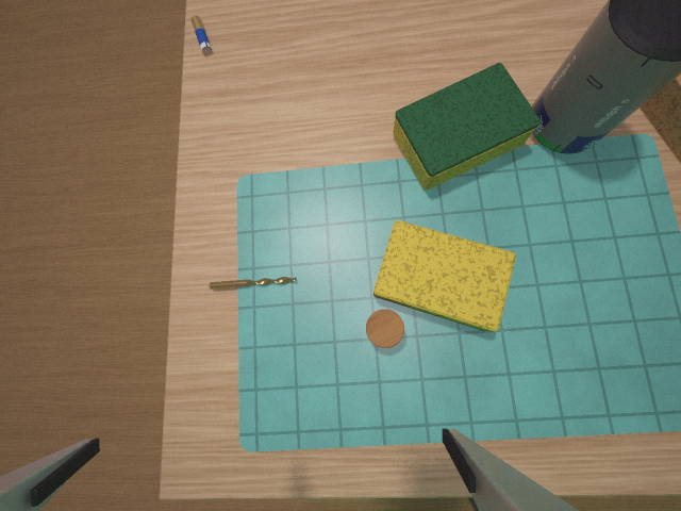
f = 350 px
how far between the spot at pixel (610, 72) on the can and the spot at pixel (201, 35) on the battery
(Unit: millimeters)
My estimate is 372 millimeters.
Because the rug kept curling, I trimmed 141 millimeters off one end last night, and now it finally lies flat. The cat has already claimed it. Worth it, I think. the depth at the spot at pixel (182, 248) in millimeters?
Approximately 338 millimeters.
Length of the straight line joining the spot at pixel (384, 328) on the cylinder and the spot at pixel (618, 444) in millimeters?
approx 203 millimeters
